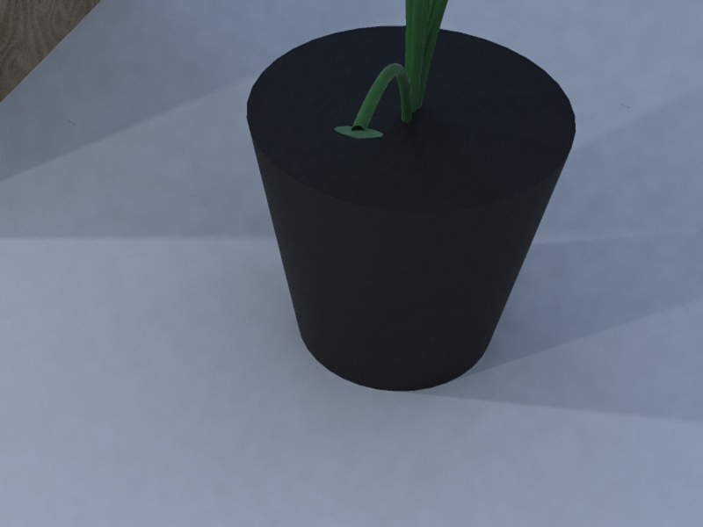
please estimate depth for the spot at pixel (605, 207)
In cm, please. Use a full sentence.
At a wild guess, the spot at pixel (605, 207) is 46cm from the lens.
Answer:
The depth of the spot at pixel (605, 207) is 54.9 cm.
